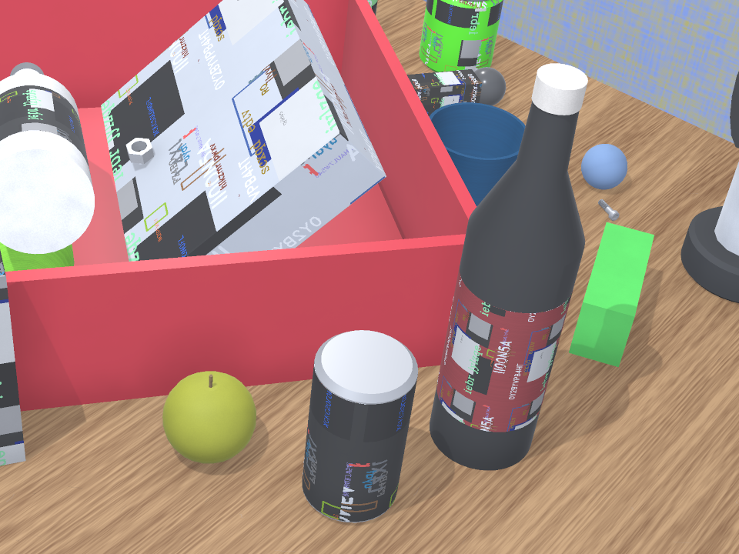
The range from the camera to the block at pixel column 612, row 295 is 97 cm.
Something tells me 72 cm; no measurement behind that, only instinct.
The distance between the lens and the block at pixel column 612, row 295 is 97 cm.
